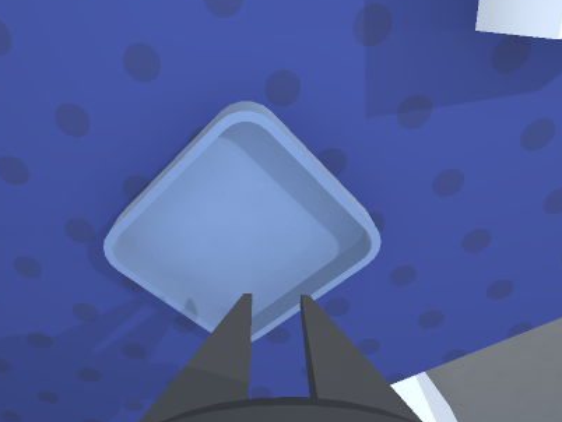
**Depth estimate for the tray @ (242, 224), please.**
I'd estimate 166 mm.

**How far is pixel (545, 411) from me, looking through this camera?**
Around 1911 mm.

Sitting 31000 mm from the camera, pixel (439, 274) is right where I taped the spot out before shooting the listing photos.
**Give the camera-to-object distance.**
It looks closer to 194 mm, so I'd double-check that 31000 mm.

